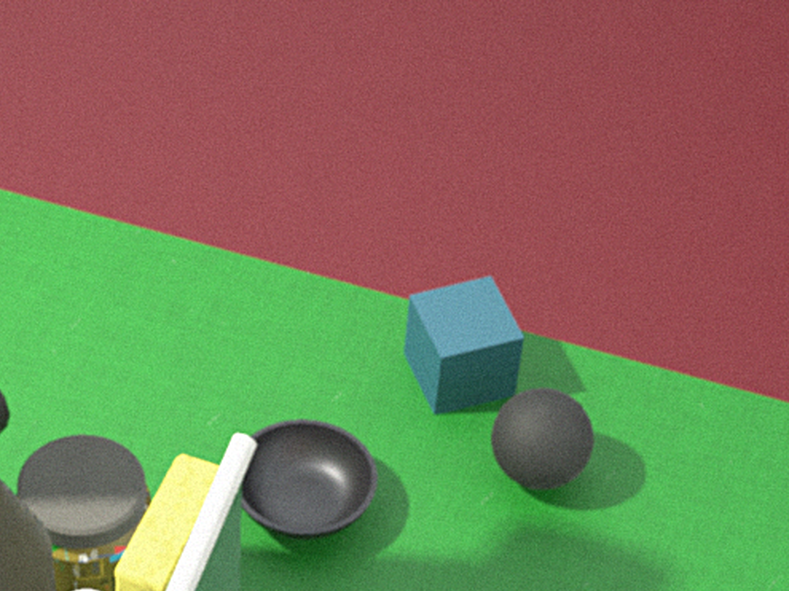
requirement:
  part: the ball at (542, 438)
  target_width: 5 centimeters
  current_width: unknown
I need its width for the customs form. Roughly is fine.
Something like 6 centimeters.
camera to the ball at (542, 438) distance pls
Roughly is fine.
Depth: 135 centimeters.
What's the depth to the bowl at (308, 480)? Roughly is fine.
It's 139 centimeters away.
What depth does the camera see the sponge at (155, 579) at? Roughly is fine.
Estimated at 102 centimeters.
